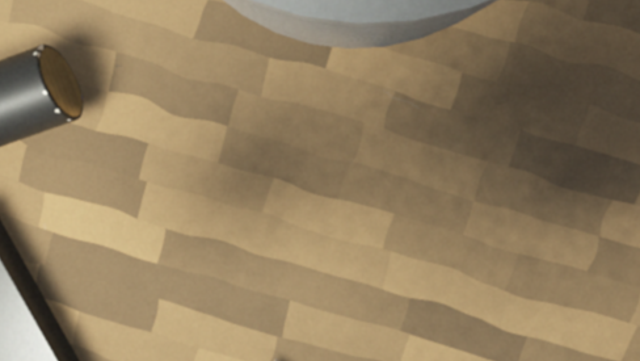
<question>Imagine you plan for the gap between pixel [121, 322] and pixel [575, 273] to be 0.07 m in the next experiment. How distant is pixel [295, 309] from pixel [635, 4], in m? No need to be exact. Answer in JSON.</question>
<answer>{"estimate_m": 0.11}</answer>
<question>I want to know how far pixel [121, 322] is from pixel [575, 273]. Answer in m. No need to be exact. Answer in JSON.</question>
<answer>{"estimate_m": 0.12}</answer>
